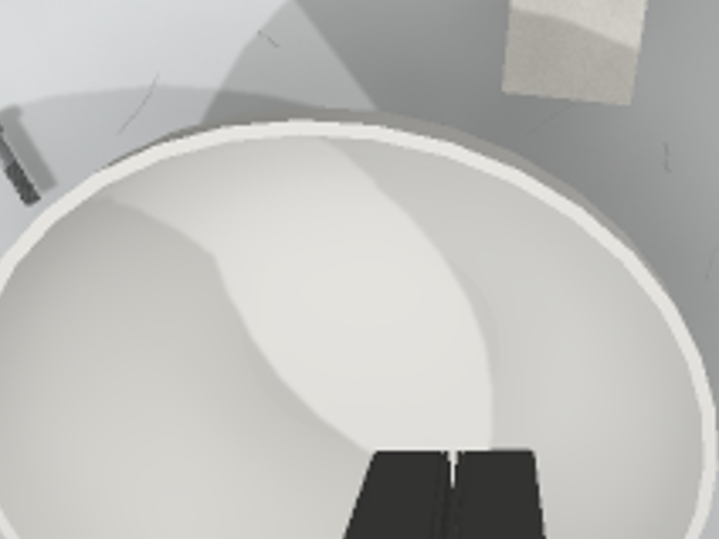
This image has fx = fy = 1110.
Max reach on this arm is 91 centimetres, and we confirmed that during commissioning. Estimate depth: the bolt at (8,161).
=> about 27.7 centimetres
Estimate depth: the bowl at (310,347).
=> about 29.4 centimetres
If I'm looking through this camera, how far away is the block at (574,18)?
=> about 21.3 centimetres
